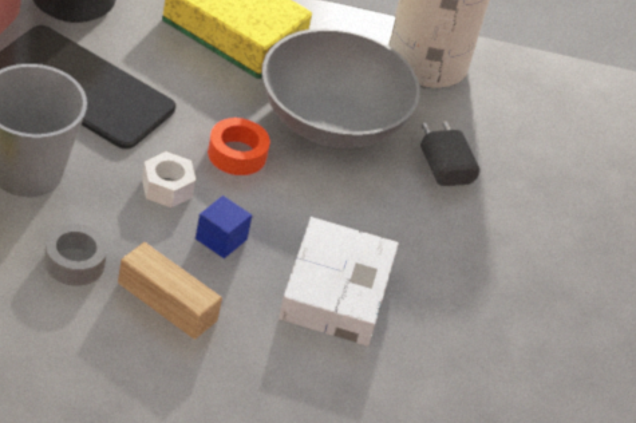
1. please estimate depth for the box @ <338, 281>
Approximately 4.8 ft.
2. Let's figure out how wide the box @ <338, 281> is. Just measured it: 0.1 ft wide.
0.1 ft.
